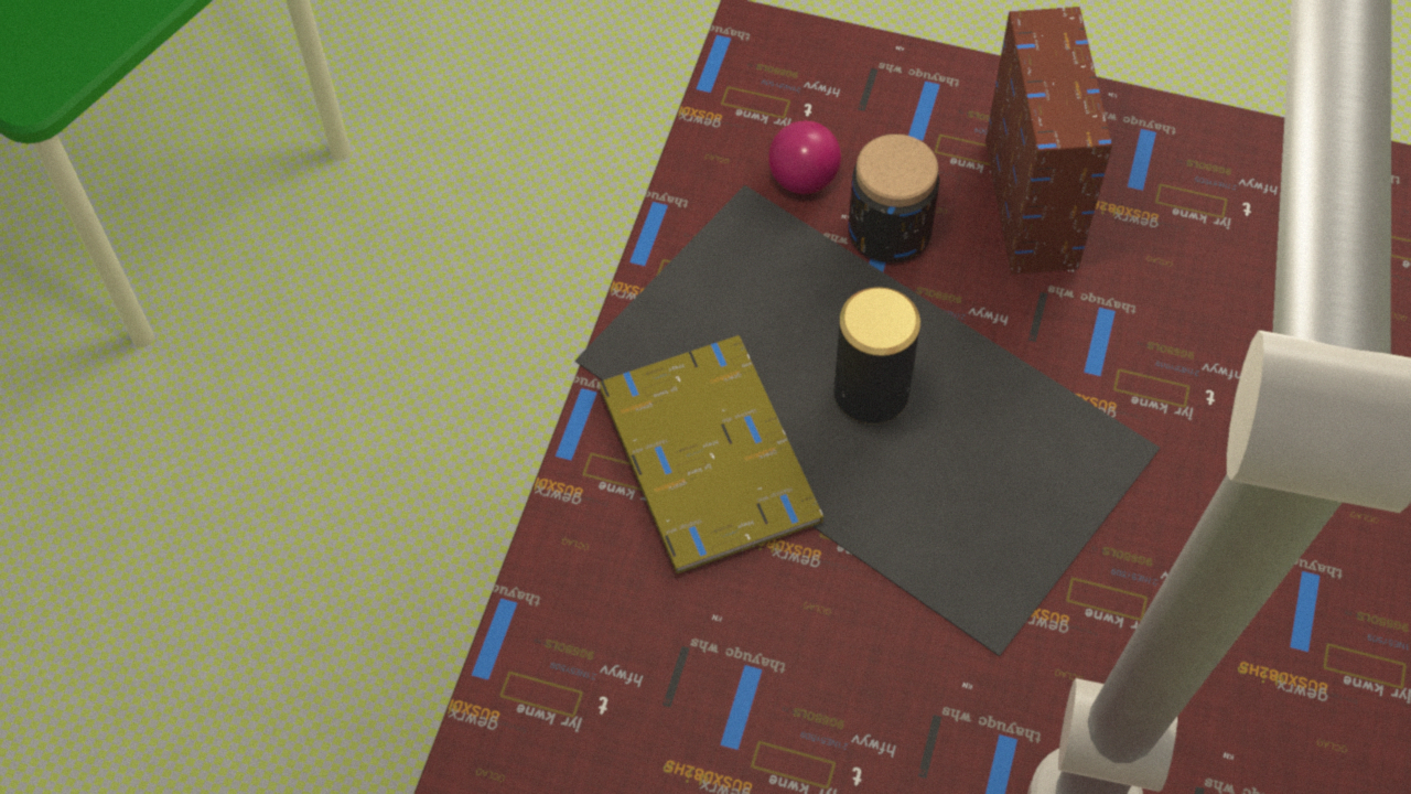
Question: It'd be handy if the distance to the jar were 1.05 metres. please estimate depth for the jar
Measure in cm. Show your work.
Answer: True size ≈ 7.4 cm
Endpoints: (851, 194), (936, 202)
Size in pixels = √((936 - 851)² + (202 - 194)²) = 85 px
Focal length ≈ 1940 px
Depth = focal length · true size / size in pixels = 1940 · 7.4 / 85 = 168.9 cm
